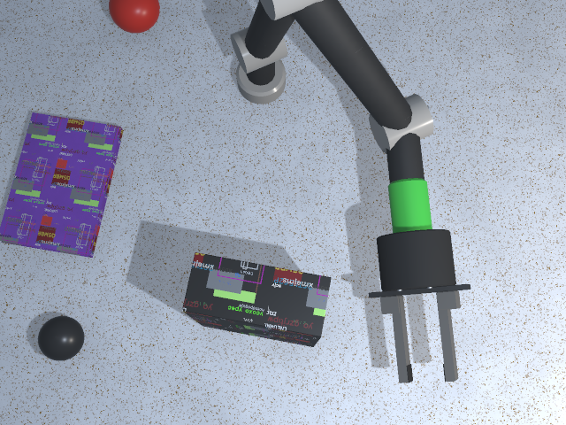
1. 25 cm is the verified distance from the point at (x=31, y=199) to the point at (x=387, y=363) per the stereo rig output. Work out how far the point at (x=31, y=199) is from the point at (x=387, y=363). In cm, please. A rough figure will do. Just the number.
25
